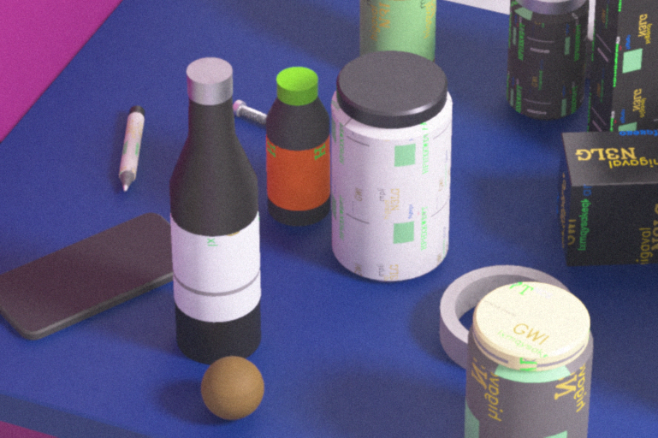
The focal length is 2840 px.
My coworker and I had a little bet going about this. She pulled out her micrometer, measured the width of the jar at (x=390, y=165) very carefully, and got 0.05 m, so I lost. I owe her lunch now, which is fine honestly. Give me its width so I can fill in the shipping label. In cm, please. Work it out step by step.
Real size ≈ 5.0 cm (your figure)
There's nothing to calculate: the width is 5.0 cm.
